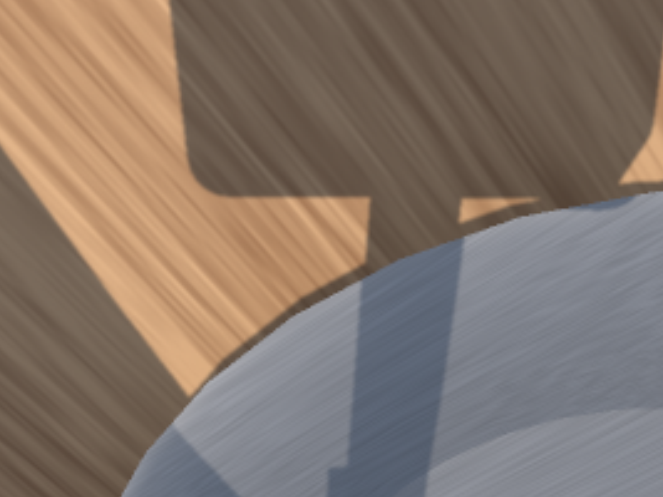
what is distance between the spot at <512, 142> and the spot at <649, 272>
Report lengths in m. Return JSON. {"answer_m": 0.03}
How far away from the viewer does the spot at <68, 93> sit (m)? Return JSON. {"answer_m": 0.154}
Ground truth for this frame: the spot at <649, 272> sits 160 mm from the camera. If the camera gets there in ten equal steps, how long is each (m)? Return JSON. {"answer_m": 0.016}
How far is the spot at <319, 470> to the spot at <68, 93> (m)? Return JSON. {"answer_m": 0.083}
